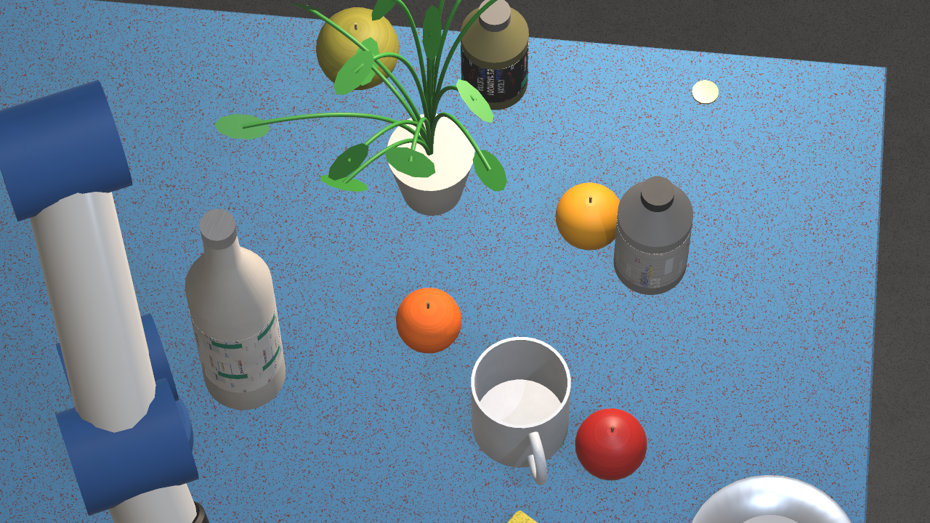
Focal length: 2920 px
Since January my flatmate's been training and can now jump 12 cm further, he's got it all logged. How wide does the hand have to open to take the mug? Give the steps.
Distance ≈ 260.3 cm
Edges: (471, 407), (568, 413)
Span in pixels = √((568 - 471)² + (413 - 407)²) = 97 px
Real span = distance · span in pixels / focal length = 260.3 · 97 / 2920 = 8.6 cm
